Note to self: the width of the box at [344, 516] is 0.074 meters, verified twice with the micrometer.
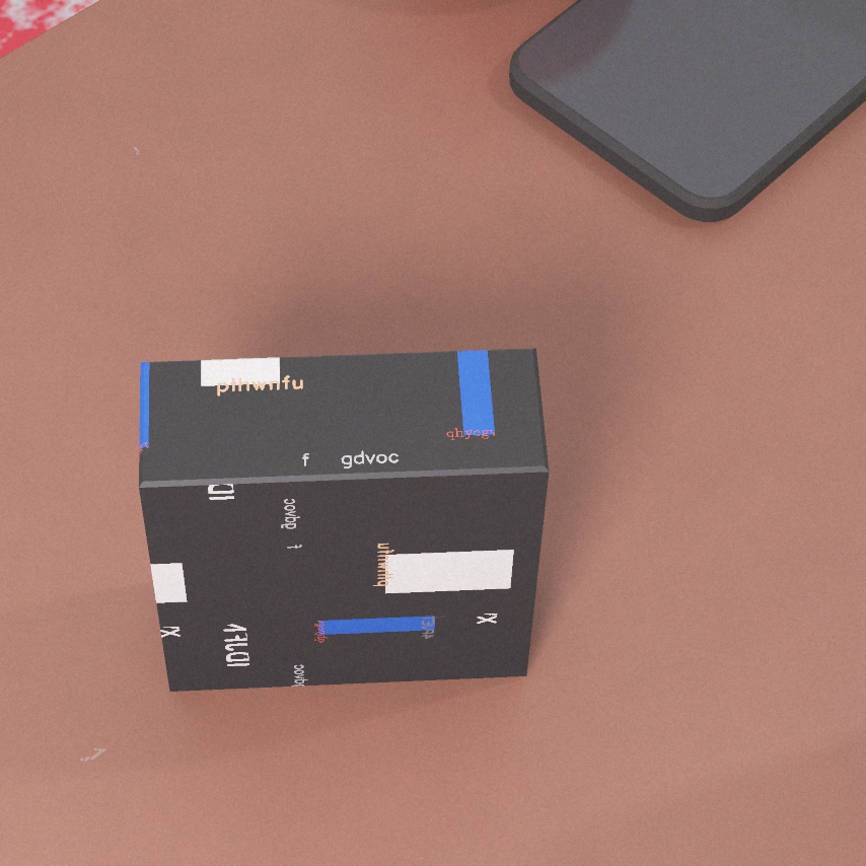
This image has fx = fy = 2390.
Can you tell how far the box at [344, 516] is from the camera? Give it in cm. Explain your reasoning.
Physical size = 7.4 cm, as given
Edges: (145, 527), (544, 512)
Size in the image = √((544 - 145)² + (527 - 512)²) = 399 px
Depth = focal length × physical size / size in the image = 2390 × 7.4 / 399 = 44.3 cm
